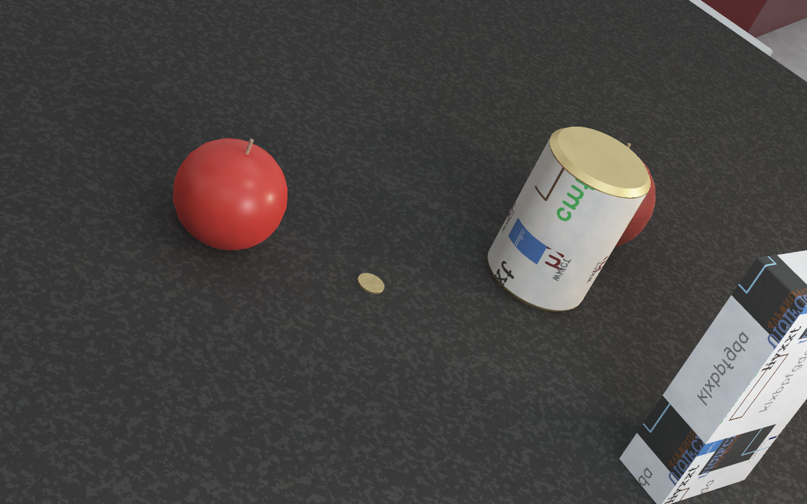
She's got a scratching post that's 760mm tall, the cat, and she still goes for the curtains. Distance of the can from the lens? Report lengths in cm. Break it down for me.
Real size ≈ 12.7 cm
Edges: (518, 299), (614, 138)
Apparent size = √((614 − 518)² + (299 − 138)²) = 187 px
Focal length ≈ 1410 px
Distance from the camera = focal length × real size / apparent size = 1410 × 12.7 / 187 = 95.8 cm
